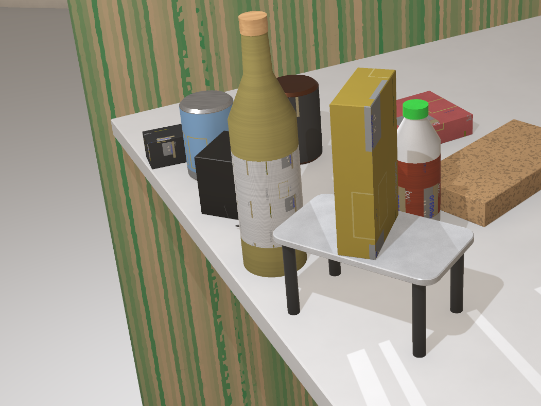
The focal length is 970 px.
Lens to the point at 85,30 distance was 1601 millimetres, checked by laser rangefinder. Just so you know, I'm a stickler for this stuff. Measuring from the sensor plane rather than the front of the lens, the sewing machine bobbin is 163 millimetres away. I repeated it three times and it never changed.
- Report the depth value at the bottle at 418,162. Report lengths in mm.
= 1142
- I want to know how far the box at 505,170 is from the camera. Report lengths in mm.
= 1234
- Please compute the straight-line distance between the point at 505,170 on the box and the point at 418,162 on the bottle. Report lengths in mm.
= 155
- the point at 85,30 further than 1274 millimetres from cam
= Yes.
